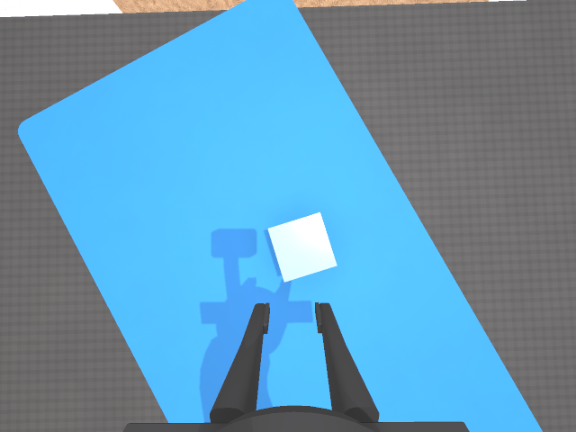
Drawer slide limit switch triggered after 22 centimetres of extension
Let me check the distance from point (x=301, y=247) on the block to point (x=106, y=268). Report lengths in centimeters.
21.9 centimetres
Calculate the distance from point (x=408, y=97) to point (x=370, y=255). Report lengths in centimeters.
18.4 centimetres
